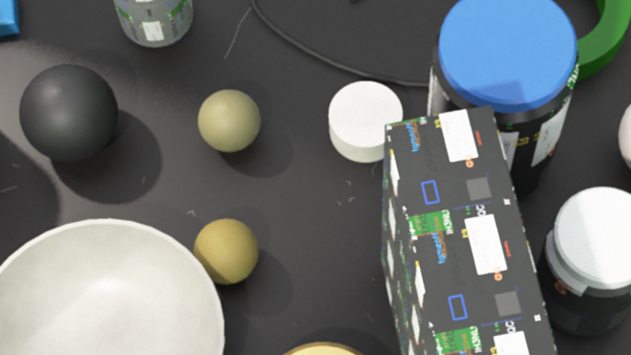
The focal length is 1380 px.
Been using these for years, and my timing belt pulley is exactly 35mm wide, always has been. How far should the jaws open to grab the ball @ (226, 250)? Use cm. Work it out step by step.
Depth ~ 89.4 cm
Edge pixels: (204, 267), (252, 232)
Size in the image = sqrt((252 - 204)**2 + (267 - 232)**2) = 59 px
Actual size = depth * size in the image / focal length = 89.4 * 59 / 1380 = 3.8 cm
